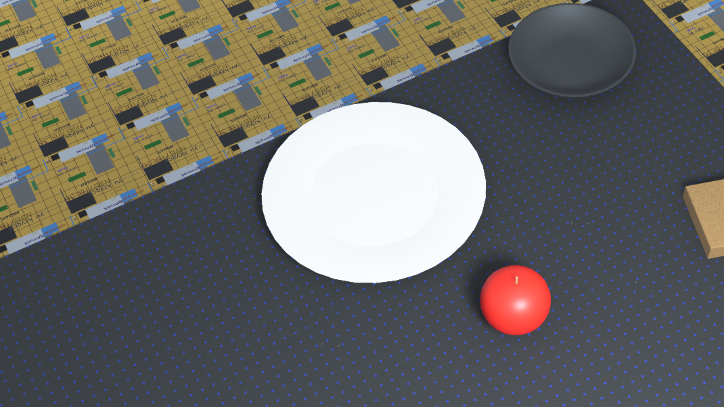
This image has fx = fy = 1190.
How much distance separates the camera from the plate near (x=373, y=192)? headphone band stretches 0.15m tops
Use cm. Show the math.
Actual size ~ 25.3 cm
Edges: (262, 192), (485, 192)
Apparent size = 485 - 262 = 223 px
Depth = focal length * actual size / apparent size = 1190 * 25.3 / 223 = 135.0 cm
